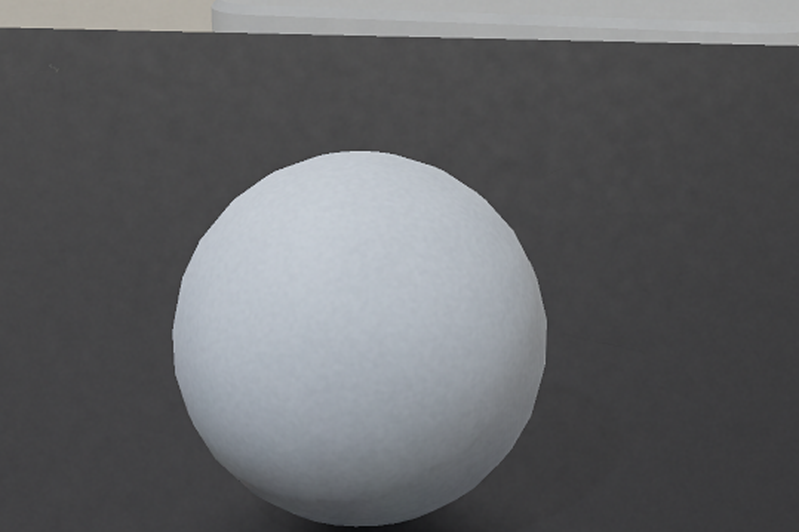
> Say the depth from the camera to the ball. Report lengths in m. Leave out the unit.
0.194
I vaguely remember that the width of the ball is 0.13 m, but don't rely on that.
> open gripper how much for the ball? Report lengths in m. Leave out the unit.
0.041
